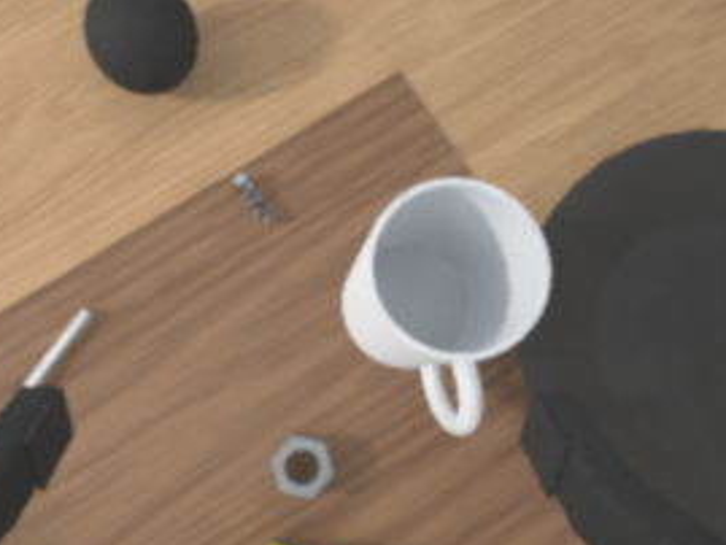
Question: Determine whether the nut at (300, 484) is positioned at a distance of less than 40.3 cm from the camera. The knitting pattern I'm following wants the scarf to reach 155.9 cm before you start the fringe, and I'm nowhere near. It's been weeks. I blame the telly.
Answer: yes

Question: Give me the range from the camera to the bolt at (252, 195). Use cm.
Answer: roughly 34.2 cm

